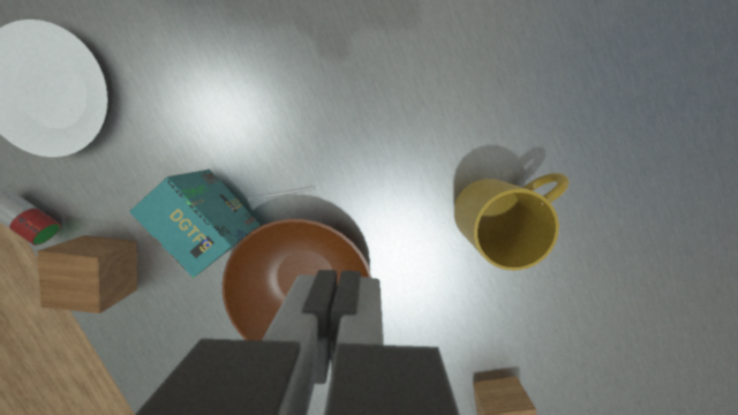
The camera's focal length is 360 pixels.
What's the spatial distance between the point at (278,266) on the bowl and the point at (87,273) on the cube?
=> 19.4 centimetres.
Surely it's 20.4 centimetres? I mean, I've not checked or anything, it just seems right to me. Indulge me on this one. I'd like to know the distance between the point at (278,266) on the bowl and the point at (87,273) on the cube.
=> 19.4 centimetres.
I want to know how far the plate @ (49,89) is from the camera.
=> 39.5 centimetres.
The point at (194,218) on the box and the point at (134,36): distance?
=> 22.3 centimetres.
